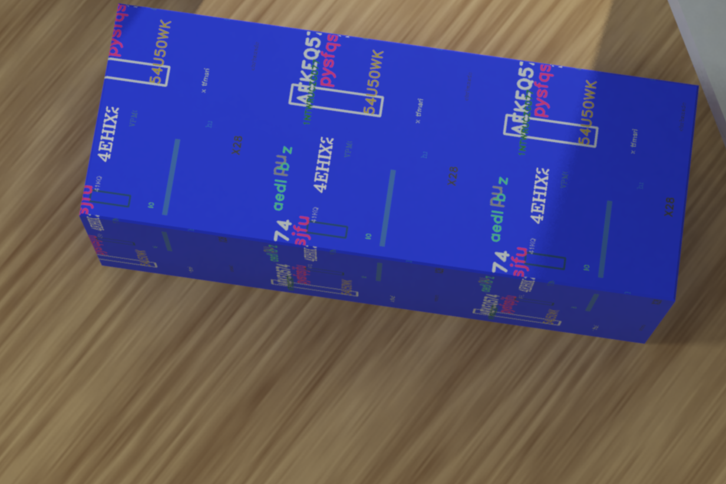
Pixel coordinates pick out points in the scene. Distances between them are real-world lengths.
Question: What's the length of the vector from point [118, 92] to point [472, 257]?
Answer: 133 mm

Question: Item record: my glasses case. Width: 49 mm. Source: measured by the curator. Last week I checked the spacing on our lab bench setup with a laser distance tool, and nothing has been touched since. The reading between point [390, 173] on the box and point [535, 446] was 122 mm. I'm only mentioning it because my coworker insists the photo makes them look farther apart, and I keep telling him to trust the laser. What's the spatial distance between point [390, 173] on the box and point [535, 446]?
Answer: 122 mm

